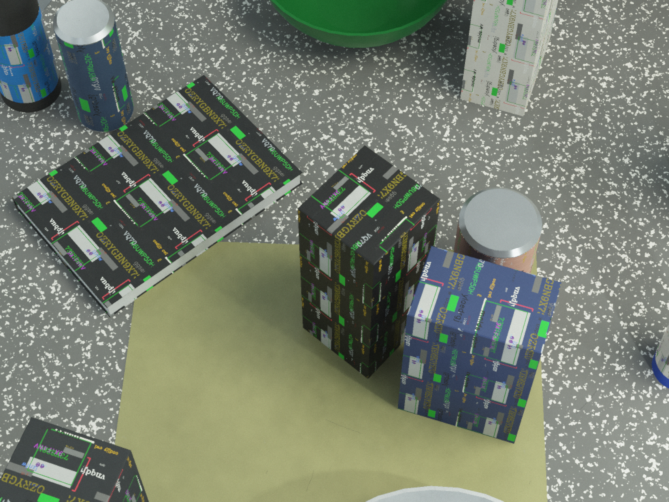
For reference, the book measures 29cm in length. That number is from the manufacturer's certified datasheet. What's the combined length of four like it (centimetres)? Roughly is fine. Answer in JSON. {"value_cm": 116}
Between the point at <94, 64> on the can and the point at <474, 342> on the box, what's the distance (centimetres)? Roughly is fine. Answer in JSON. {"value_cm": 57}
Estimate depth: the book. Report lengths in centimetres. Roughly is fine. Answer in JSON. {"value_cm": 155}
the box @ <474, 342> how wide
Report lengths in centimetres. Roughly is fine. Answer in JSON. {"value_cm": 13}
